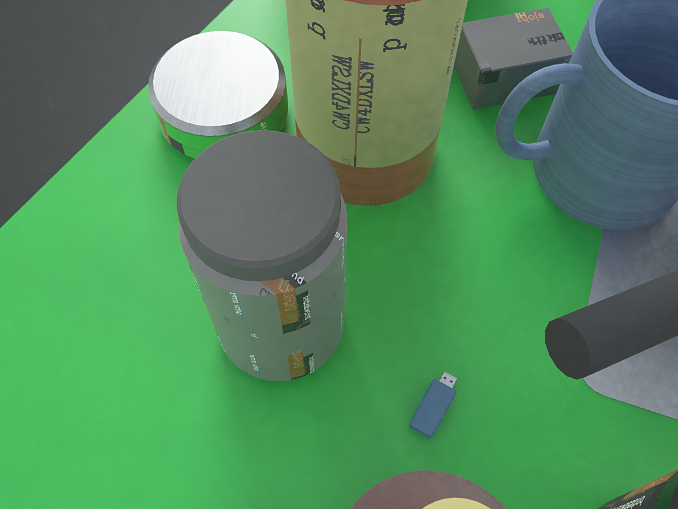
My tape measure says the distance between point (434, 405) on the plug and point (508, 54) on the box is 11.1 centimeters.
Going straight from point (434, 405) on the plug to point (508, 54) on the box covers 11.1 centimeters.
